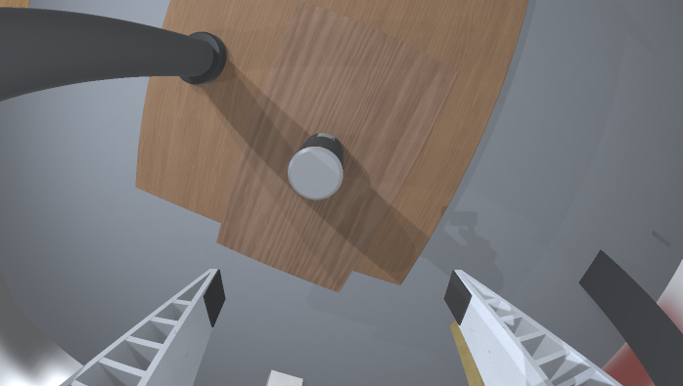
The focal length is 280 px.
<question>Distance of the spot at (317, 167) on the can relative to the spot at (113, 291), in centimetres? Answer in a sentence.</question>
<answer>They're about 229.6 cm apart.</answer>
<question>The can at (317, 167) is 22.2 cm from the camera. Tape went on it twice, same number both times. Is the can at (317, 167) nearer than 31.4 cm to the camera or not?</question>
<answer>yes</answer>
